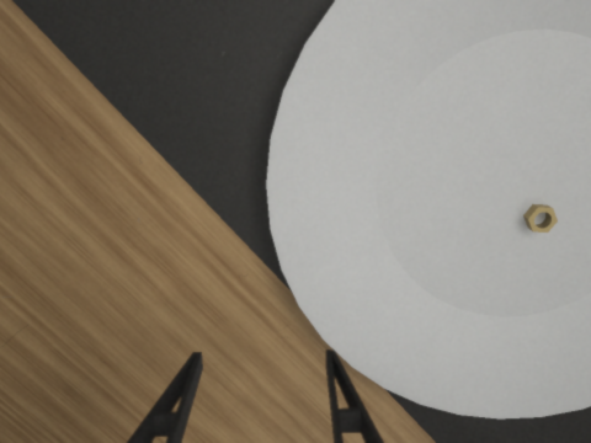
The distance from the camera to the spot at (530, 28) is 0.23 m.
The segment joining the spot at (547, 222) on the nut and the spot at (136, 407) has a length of 0.253 m.
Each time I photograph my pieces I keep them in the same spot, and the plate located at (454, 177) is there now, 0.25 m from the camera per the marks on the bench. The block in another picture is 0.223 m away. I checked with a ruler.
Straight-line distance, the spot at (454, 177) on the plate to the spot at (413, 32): 0.073 m.
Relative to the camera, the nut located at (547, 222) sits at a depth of 0.251 m.
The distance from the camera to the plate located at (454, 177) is 0.25 m.
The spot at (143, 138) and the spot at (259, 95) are 0.063 m apart.
